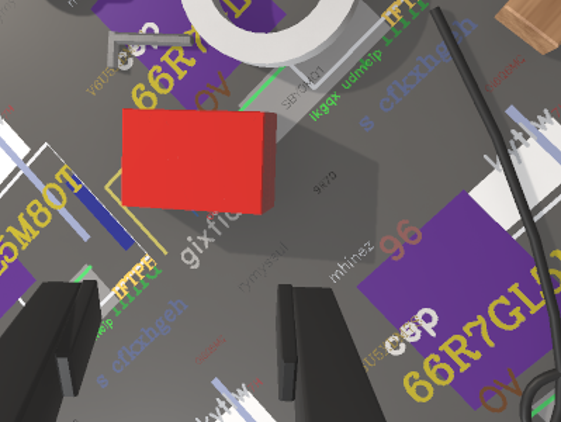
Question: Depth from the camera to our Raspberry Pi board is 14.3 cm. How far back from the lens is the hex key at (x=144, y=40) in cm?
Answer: Depth: 38.8 cm.

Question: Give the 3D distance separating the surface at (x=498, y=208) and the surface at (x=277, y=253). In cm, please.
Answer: I get 13.8 cm.

